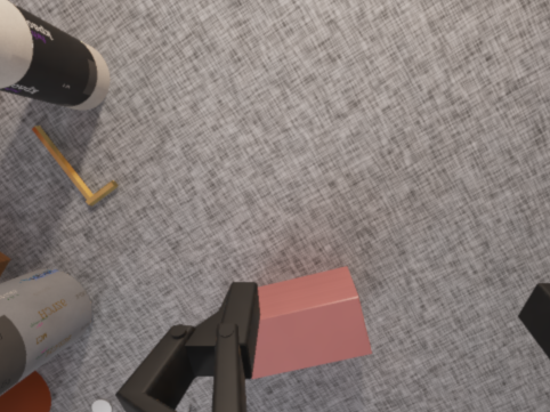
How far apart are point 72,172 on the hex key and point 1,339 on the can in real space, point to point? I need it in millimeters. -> 133 mm
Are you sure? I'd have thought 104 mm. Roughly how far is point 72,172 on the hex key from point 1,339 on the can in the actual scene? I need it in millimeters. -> 133 mm
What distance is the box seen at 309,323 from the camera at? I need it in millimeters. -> 206 mm
